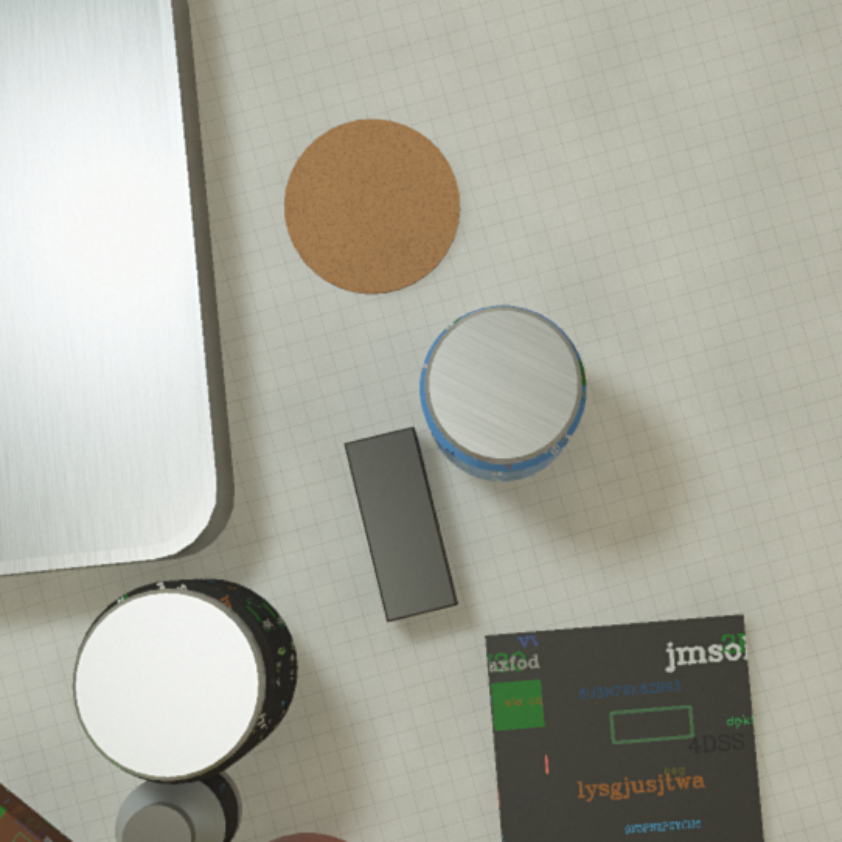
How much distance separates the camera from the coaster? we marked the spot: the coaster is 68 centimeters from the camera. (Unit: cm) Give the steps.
Distance from the camera = 68.0 cm (as stated)
No estimate is needed, so the answer is 68.0 cm.
